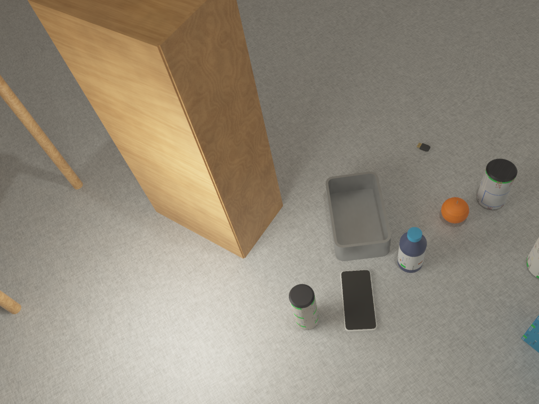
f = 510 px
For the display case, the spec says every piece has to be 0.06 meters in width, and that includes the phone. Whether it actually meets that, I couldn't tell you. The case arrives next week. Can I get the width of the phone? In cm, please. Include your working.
Distance ≈ 115.1 cm
Edge pixels: (342, 302), (373, 299)
Apparent span = √((373 − 342)² + (302 − 299)²) = 31 px
Physical span = distance × apparent span ÷ focal length = 115.1 × 31 ÷ 510 = 7.0 cm
